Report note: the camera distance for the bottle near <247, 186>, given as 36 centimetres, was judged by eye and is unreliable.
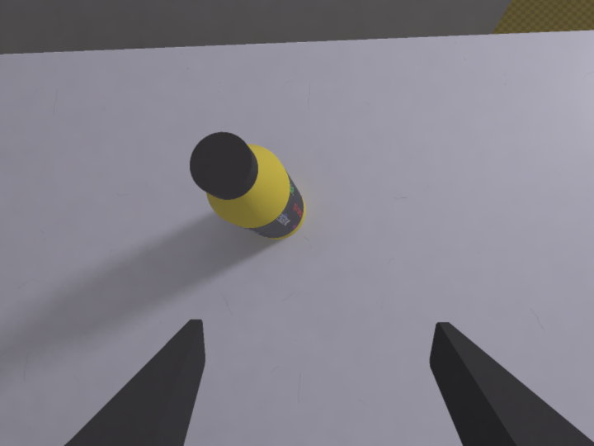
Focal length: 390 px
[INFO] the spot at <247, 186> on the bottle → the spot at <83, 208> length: 23.4 centimetres
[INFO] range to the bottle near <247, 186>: 18.8 centimetres
